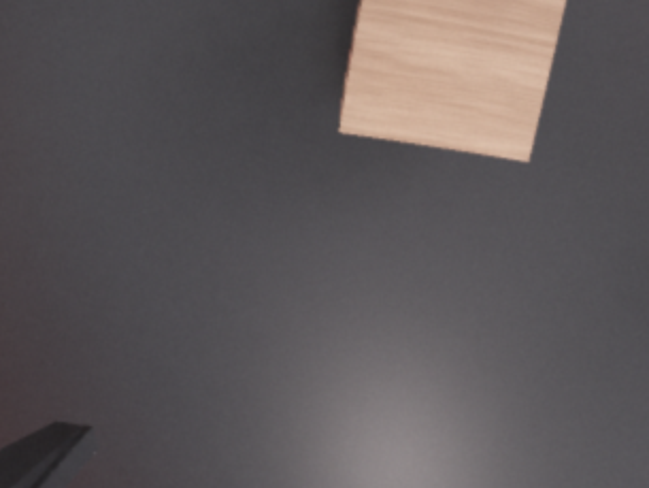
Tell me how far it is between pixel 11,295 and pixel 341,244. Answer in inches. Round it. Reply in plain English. The distance is about 5 inches.
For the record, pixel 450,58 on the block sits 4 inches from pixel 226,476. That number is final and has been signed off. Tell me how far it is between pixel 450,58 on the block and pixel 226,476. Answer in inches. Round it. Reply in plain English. It's 4 inches.
